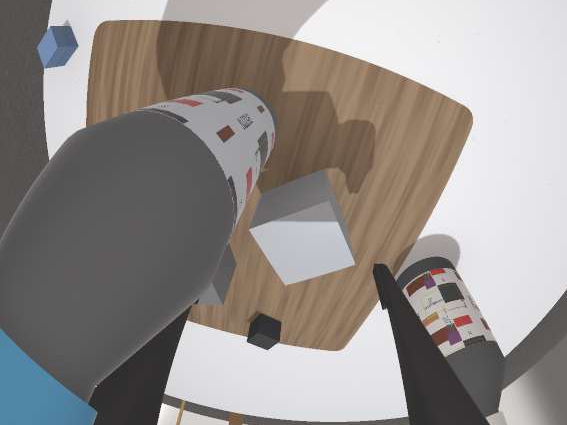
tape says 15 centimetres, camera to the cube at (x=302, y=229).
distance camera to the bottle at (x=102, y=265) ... 3 centimetres
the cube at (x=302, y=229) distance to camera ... 15 centimetres
